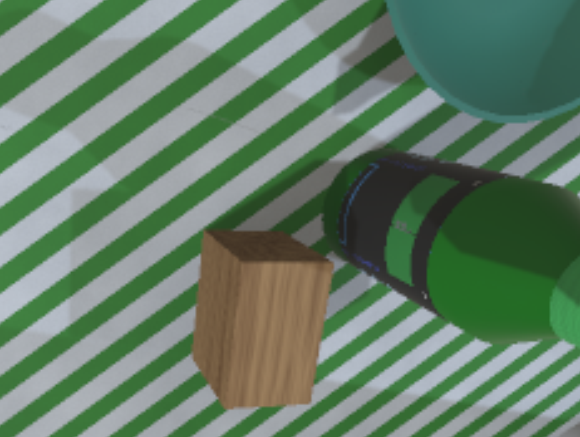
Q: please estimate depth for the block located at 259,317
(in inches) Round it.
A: About 9 in.
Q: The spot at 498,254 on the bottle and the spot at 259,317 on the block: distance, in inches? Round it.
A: Straight line: 3 in.
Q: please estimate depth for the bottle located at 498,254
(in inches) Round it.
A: 8 in from the camera.
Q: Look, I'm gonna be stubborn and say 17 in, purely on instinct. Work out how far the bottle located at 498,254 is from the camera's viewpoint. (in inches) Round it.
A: 8 in, roughly.
